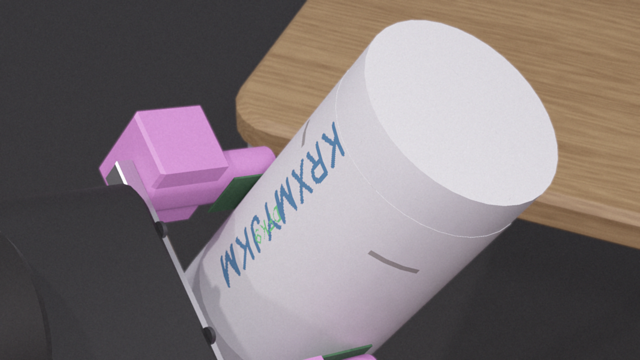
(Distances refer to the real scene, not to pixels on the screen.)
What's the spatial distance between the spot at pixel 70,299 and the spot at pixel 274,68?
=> 27.8 inches
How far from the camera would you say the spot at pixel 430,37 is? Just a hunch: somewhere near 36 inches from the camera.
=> 15.6 inches
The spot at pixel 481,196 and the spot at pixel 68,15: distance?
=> 65.3 inches
